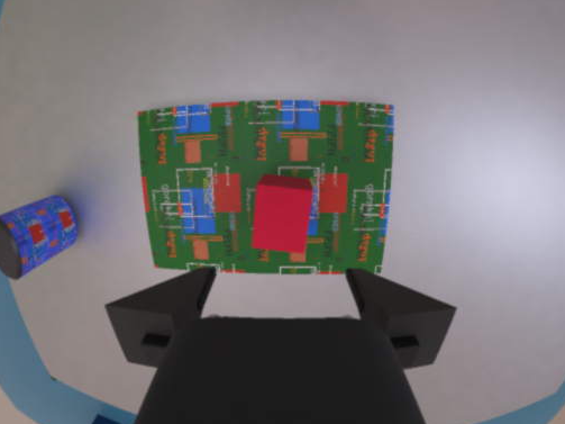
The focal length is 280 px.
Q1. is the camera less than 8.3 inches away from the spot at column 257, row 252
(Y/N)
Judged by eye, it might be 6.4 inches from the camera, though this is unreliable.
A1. N

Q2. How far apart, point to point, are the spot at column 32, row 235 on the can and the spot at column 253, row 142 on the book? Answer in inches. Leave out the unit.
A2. 10.3

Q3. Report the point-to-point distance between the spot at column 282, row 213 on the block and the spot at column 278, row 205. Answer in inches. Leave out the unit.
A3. 0.3

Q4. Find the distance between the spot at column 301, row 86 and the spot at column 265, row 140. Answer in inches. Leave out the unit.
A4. 2.5

